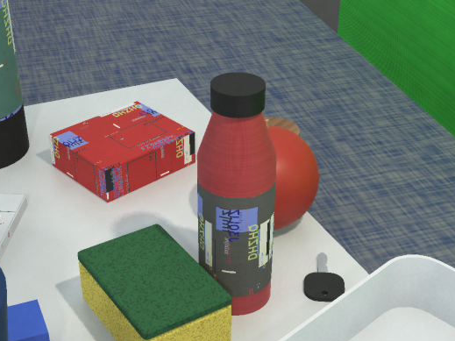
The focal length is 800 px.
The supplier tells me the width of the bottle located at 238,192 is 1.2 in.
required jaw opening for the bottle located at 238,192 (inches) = 1.2
